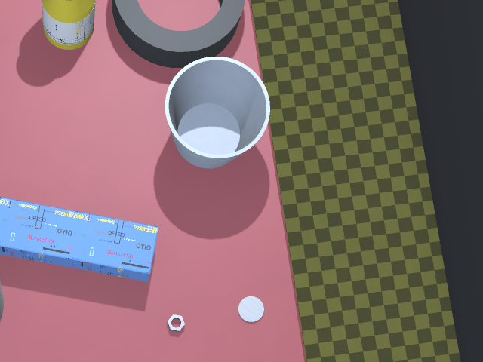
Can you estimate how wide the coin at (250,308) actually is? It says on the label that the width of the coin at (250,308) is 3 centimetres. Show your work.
True size ≈ 3.0 cm (your figure)
There's nothing to calculate: the width is 3.0 cm.
